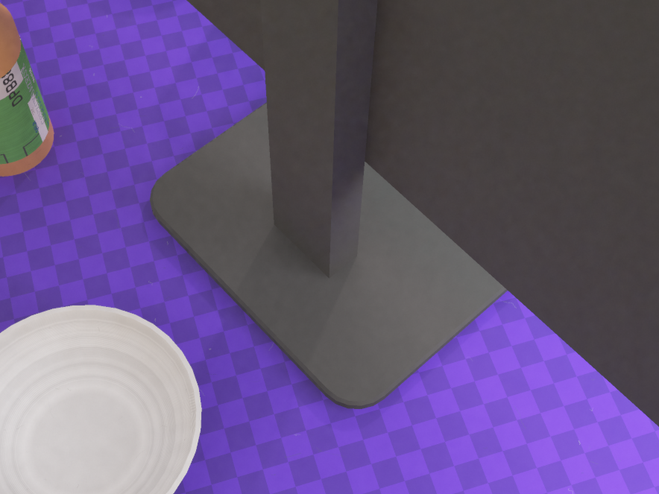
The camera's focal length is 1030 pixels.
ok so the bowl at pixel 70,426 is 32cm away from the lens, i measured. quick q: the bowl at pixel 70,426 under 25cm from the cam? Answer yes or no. No.
